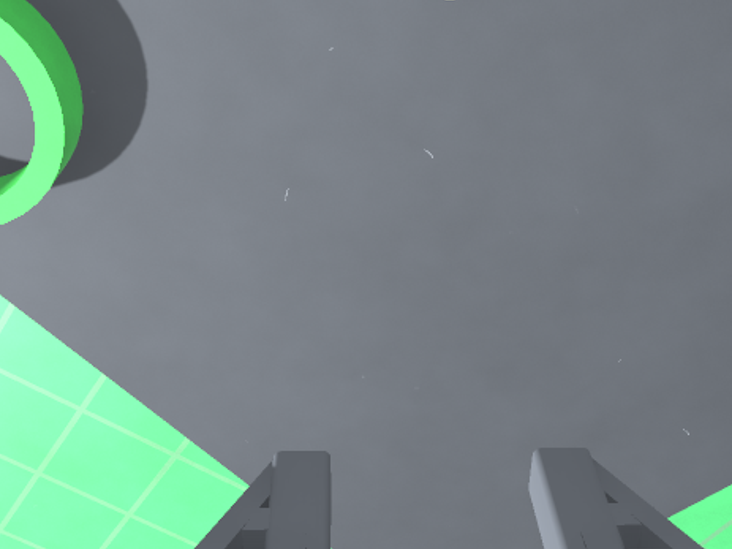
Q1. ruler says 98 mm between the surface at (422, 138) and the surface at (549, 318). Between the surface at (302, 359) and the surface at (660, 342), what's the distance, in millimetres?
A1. 152

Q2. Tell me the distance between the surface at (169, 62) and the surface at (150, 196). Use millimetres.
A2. 55

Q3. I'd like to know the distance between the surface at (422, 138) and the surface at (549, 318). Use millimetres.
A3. 98

